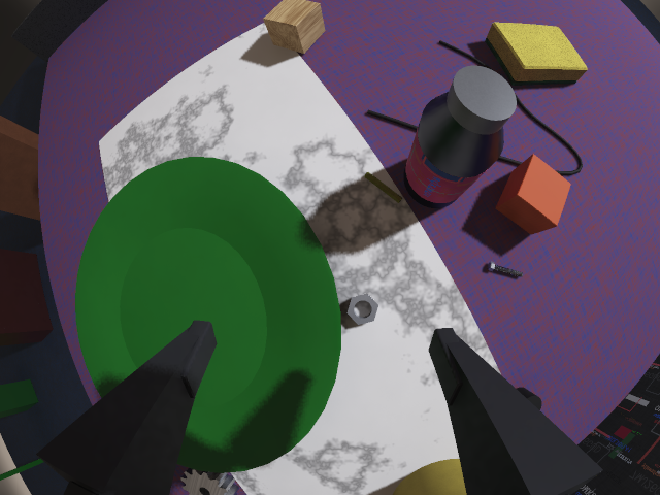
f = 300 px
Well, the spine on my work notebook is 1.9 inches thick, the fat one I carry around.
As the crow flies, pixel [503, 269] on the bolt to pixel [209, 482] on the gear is 11.7 inches.
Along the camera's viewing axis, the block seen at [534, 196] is 6.6 inches out.
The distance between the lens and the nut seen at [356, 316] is 7.8 inches.
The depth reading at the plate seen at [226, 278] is 8.6 inches.
